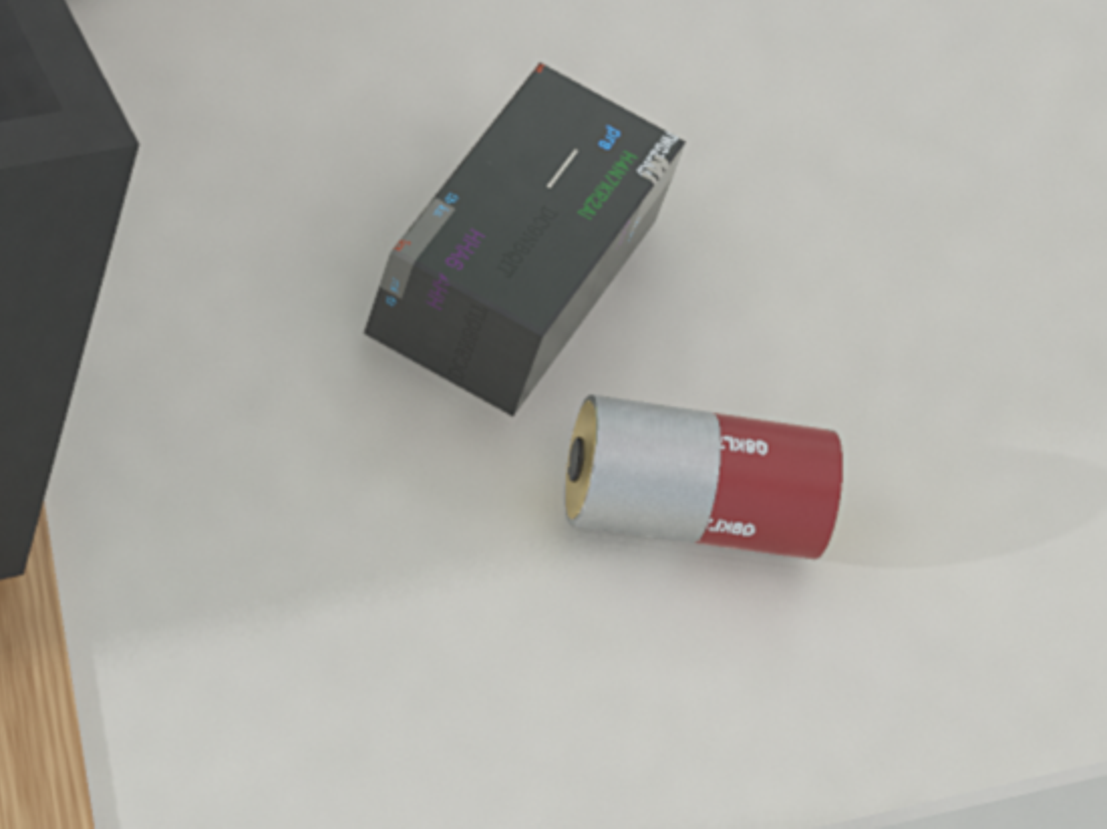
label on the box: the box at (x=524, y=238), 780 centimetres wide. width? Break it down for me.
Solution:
780 centimetres can't be right, so I'll go by the picture.
Distance from the camera ≈ 97.6 cm
Edge pixels: (446, 181), (601, 293)
Size in the image = √((601 - 446)² + (293 - 181)²) = 191 px
Focal length ≈ 4870 px
Real size = distance from the camera · size in the image / focal length = 97.6 · 191 / 4870 = 3.8 cm
